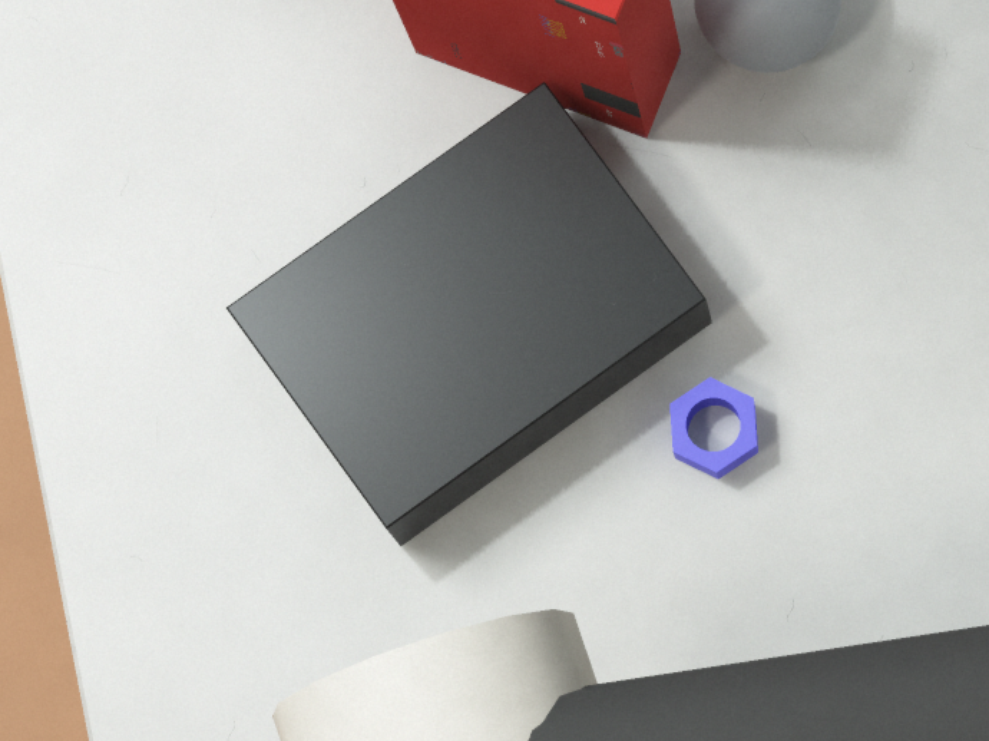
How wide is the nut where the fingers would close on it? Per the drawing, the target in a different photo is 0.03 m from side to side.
0.03 m
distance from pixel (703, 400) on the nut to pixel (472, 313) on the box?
0.1 m
